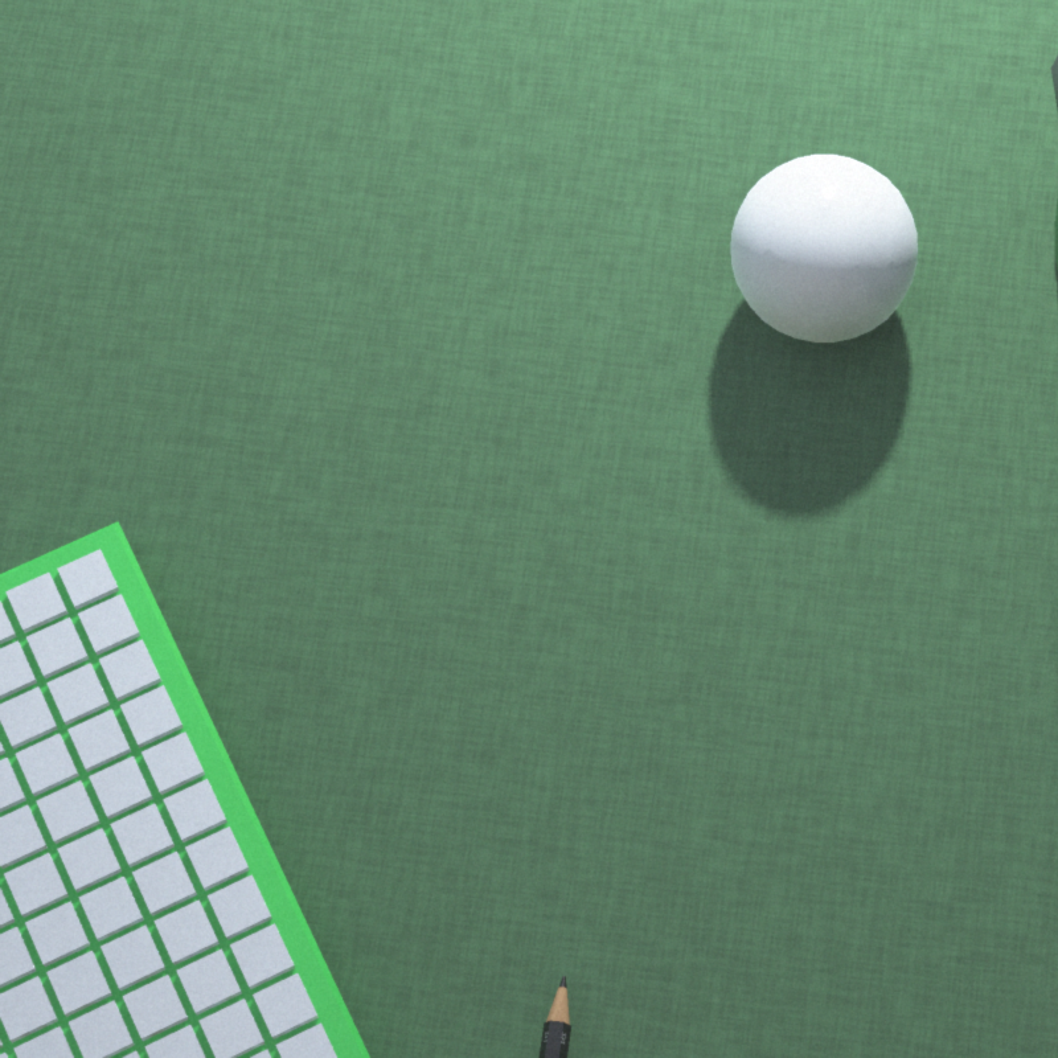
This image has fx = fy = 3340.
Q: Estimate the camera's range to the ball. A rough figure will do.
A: Close to 116 cm.
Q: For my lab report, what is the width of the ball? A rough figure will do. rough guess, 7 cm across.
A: I'd say 6 cm.
